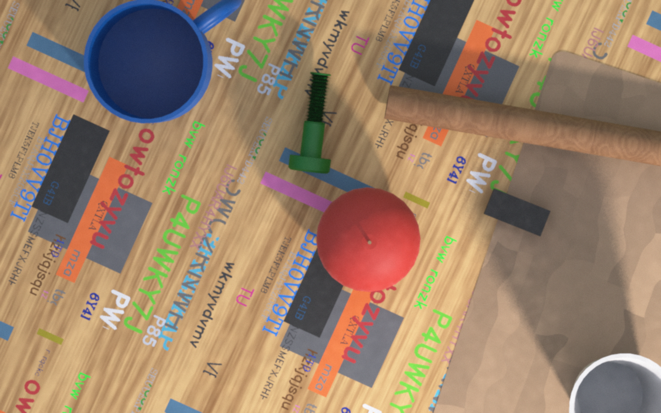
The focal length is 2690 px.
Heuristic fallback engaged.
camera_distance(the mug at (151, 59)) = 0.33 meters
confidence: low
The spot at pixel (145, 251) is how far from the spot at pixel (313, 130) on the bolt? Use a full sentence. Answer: Between the spot at pixel (313, 130) on the bolt and the spot at pixel (145, 251), the distance is 0.15 meters.
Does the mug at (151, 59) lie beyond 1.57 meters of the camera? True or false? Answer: true
